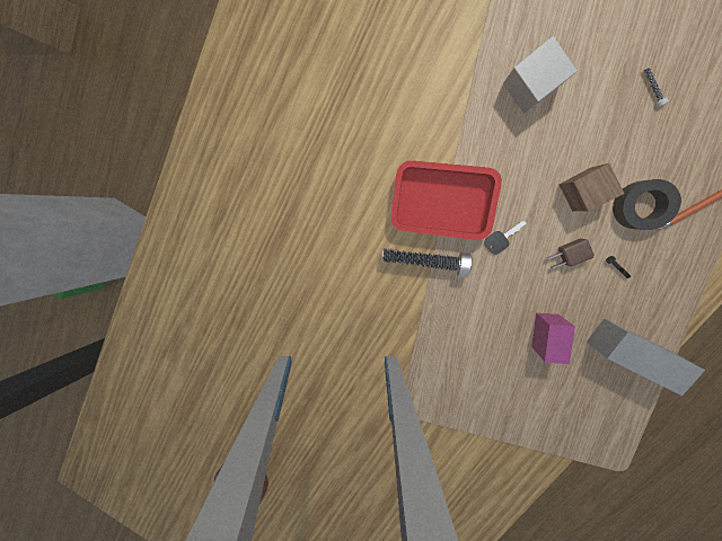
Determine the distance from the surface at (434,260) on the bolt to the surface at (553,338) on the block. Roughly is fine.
16 cm.

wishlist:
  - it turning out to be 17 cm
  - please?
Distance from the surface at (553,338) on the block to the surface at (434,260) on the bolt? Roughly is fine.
16 cm.

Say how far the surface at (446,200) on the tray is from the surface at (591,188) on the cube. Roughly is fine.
15 cm.

